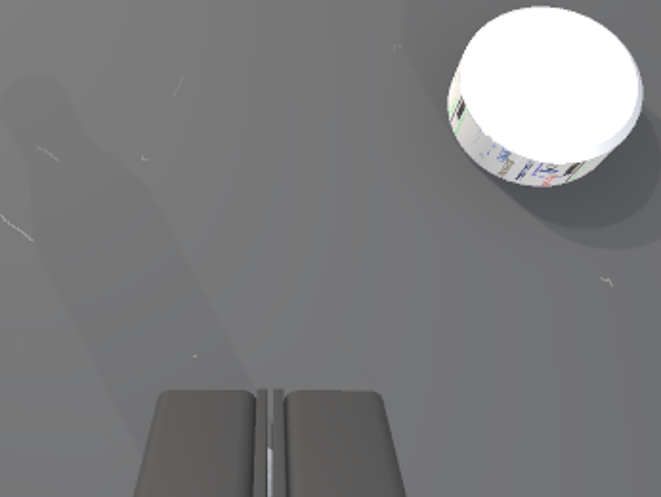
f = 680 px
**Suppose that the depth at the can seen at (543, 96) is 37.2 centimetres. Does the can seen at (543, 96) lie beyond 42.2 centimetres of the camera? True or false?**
False.

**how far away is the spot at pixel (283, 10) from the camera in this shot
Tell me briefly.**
42.8 centimetres from the camera.

